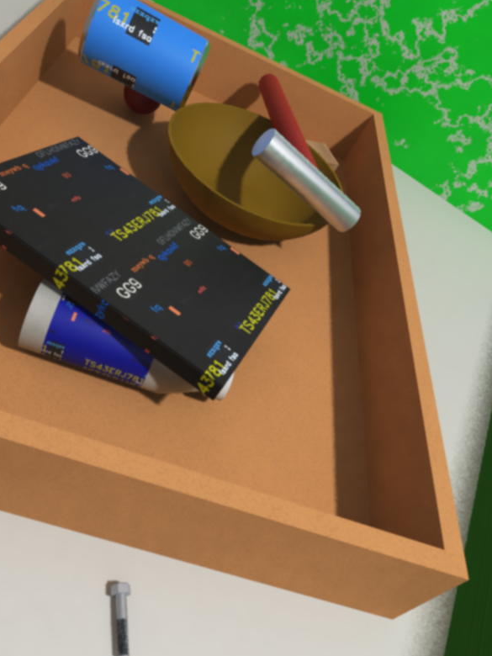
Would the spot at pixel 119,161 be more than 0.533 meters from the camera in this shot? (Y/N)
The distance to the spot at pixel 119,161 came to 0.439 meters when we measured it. N
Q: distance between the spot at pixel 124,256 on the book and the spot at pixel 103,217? 0.031 meters
